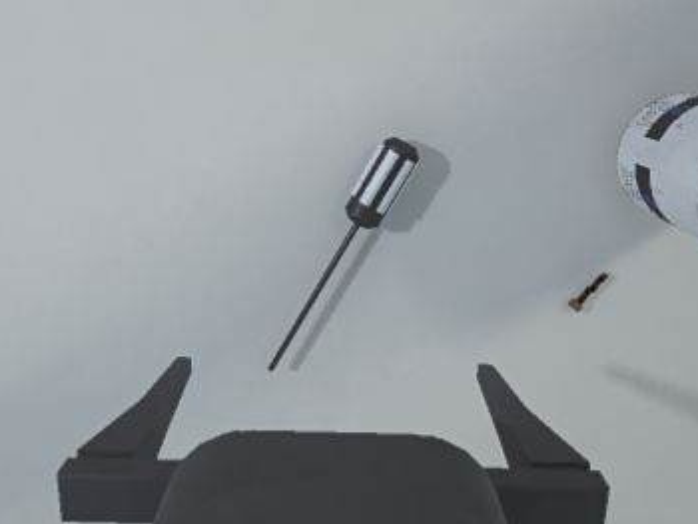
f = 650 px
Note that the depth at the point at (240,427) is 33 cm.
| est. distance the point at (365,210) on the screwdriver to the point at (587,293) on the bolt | 11 cm. |
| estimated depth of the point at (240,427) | 33 cm. |
